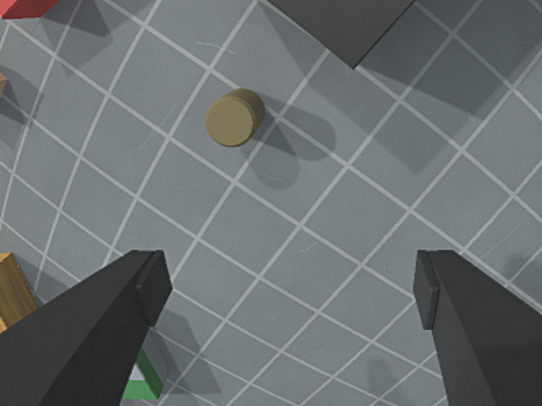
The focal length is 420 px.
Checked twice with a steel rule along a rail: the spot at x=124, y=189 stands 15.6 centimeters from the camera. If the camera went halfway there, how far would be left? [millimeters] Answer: 78 mm.
